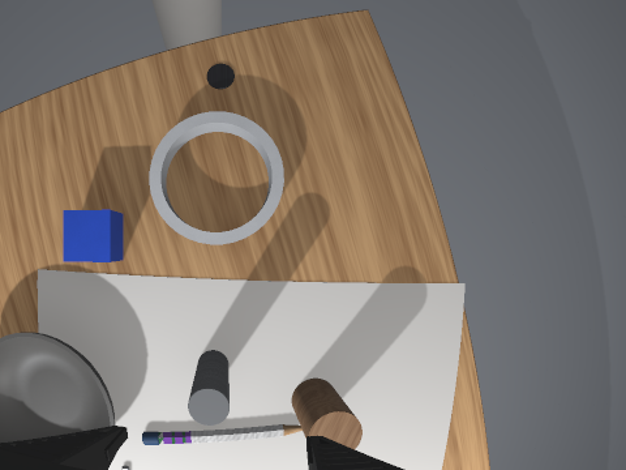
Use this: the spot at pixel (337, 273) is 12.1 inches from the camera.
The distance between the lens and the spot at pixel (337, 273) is 12.1 inches.
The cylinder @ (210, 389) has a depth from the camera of 8.1 inches.
